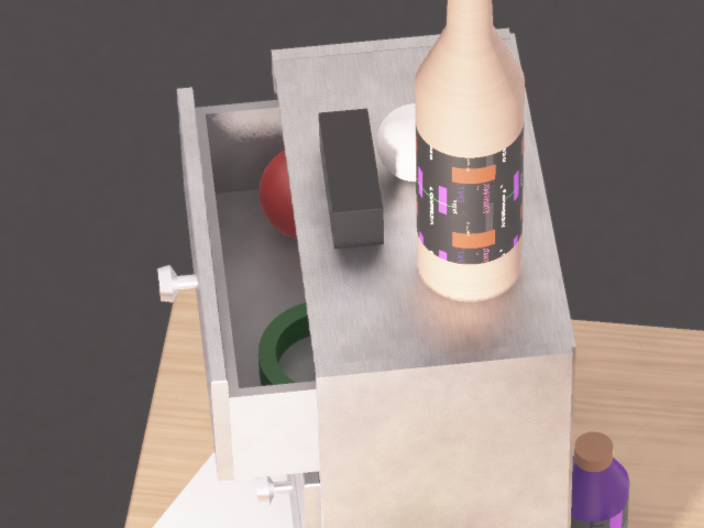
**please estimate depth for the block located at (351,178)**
Roughly 2.9 m.

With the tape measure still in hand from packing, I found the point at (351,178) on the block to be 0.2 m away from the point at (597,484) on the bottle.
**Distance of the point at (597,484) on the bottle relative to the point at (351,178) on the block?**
0.2 m.

